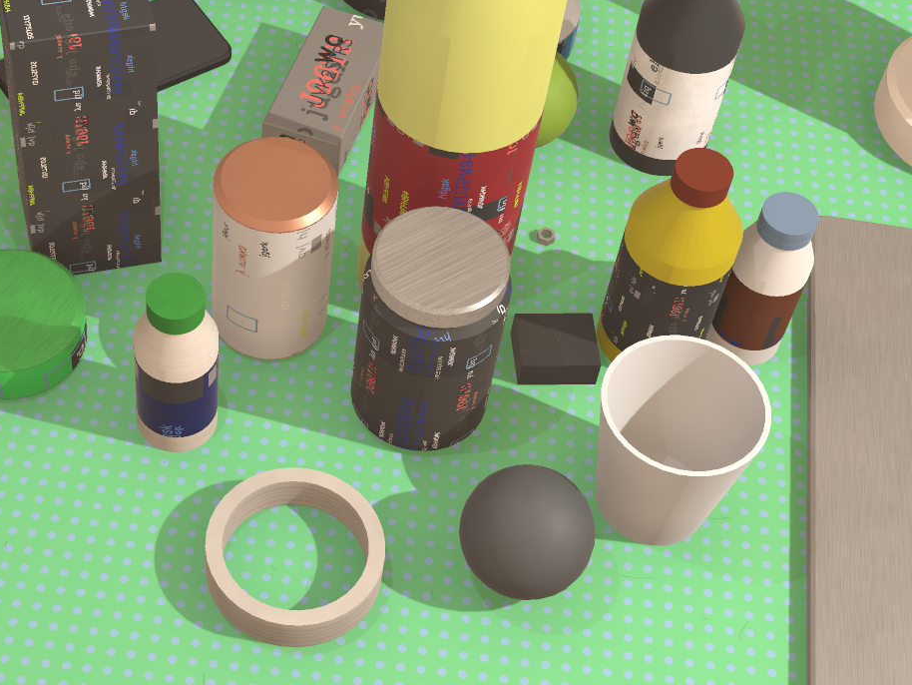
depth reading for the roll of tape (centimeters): 99.2
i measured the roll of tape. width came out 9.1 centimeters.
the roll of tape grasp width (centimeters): 9.1
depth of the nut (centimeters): 111.6
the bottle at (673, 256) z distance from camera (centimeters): 97.5
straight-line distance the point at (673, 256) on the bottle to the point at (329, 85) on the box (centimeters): 26.1
